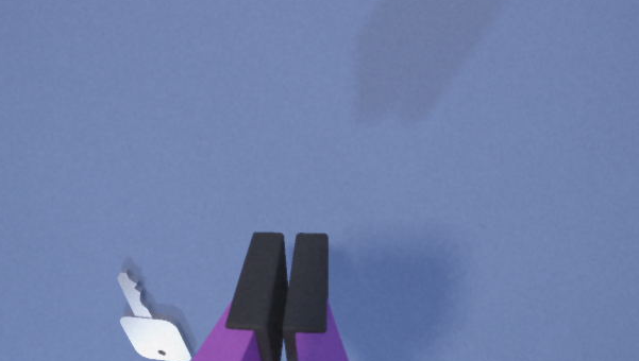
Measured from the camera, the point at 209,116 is 3.9 in away.
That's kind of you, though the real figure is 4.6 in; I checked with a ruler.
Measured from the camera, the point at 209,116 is 4.6 in away.
